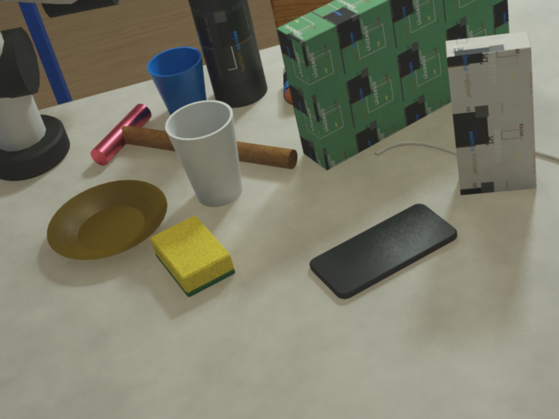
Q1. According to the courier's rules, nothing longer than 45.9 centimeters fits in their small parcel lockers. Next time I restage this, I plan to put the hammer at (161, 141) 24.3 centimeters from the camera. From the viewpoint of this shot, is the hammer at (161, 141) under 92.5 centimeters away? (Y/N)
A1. N

